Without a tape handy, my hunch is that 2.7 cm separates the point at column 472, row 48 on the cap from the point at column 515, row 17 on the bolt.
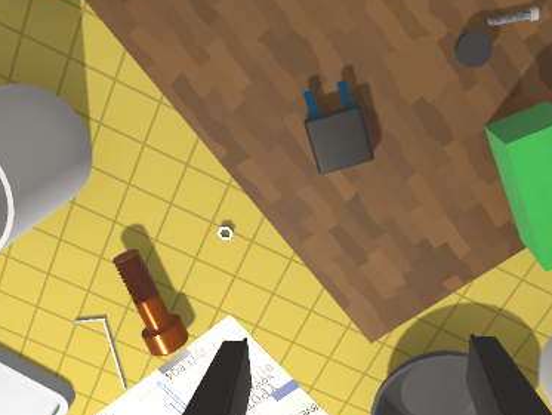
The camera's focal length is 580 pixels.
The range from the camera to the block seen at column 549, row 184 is 33.1 cm.
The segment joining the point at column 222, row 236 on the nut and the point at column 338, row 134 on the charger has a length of 11.3 cm.
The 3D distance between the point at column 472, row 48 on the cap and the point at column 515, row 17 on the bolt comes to 3.1 cm.
